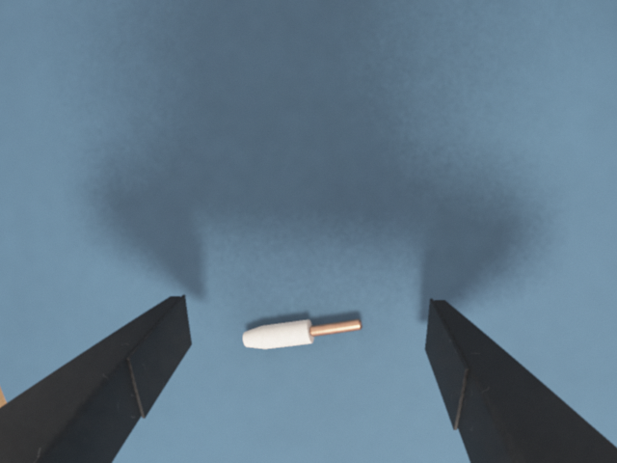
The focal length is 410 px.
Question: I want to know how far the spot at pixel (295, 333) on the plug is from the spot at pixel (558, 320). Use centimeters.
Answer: 9.4 cm.

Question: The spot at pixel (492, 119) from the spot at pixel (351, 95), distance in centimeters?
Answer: 5 cm.

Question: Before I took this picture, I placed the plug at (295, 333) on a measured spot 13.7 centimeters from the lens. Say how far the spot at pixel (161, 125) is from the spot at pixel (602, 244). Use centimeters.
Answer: 17.4 cm.

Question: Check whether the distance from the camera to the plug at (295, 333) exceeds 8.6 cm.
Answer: Yes.

